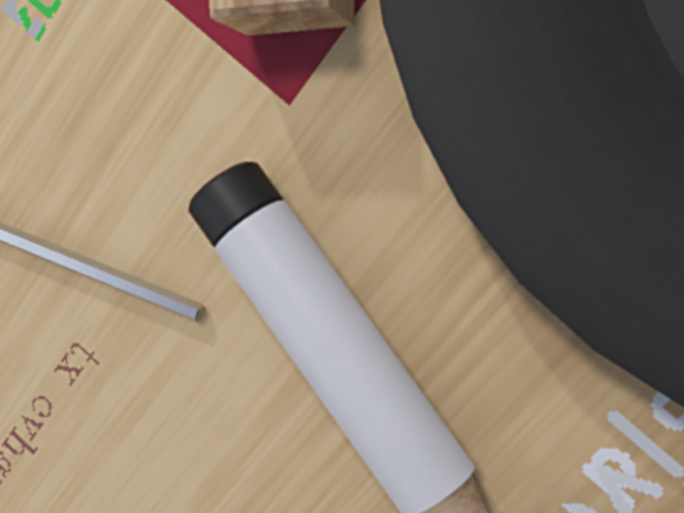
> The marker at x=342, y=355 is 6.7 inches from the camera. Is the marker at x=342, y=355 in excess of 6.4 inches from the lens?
Yes.
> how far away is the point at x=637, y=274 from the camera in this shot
6.2 inches.
